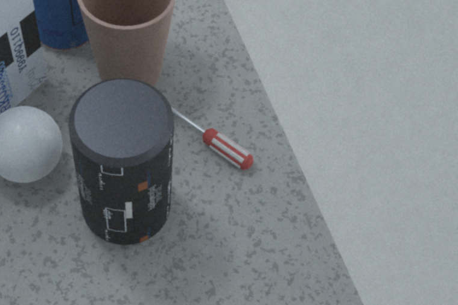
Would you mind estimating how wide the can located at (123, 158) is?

~0.062 meters.

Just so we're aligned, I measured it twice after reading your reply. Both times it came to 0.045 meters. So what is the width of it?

0.045 meters.

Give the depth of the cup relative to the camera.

~0.462 meters.

